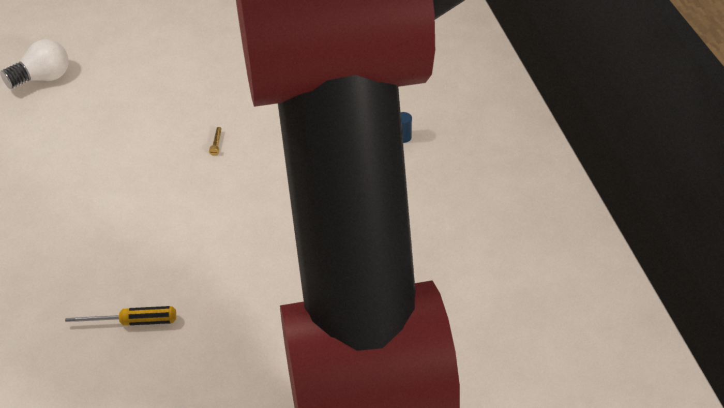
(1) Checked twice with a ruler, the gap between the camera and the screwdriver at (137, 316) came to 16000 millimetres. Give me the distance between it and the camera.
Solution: Roughly 948 millimetres. The 16000 millimetres figure must have the wrong number or unit.
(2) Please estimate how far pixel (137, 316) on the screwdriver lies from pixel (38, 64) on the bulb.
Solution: roughly 411 millimetres
